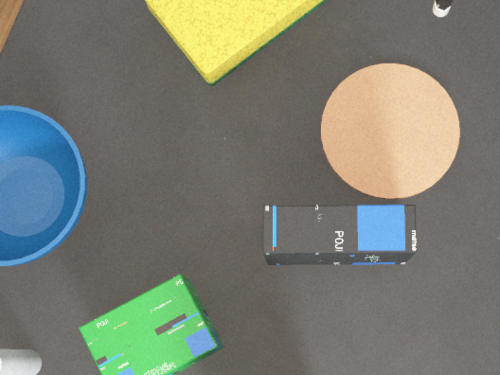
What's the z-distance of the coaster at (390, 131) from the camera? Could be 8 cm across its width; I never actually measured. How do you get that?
True span ~ 9.1 cm
Edge pixels: (321, 131), (458, 131)
Span in the image = 458 - 321 = 137 px
Focal length ~ 900 px
Depth = focal length * true span / span in the image = 900 * 9.1 / 137 = 59.8 cm
